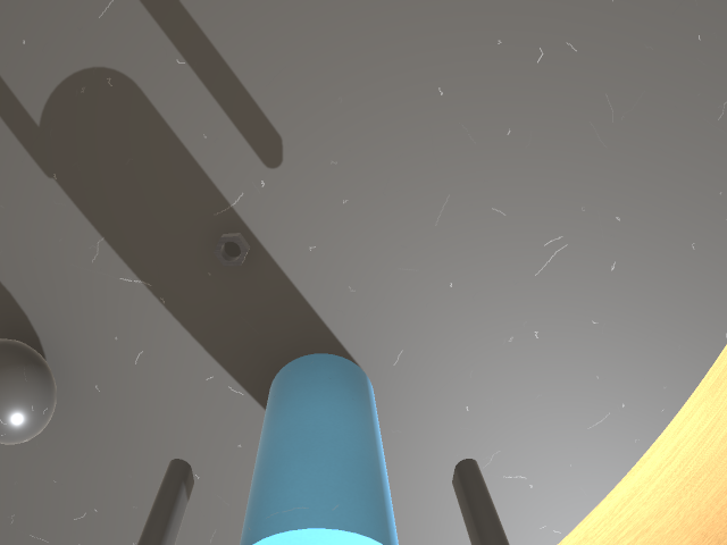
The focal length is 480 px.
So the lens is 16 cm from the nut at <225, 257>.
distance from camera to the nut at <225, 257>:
16 cm
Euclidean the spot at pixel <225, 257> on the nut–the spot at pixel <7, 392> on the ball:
10 cm
